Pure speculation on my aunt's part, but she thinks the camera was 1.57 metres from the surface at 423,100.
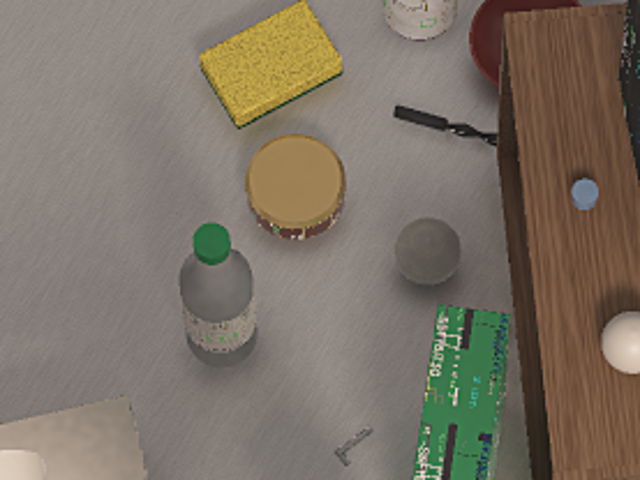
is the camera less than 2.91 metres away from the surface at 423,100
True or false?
False

